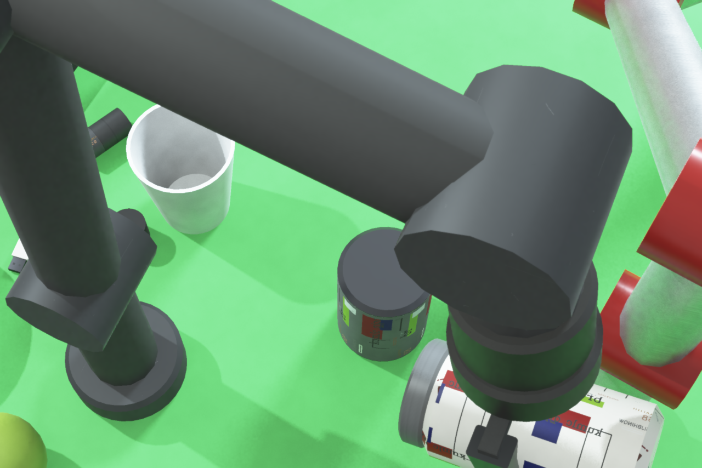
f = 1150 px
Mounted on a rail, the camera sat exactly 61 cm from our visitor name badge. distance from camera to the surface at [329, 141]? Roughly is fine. About 42 cm
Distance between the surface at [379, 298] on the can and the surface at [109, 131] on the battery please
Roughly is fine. About 31 cm
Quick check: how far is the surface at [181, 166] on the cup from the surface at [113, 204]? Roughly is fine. About 7 cm
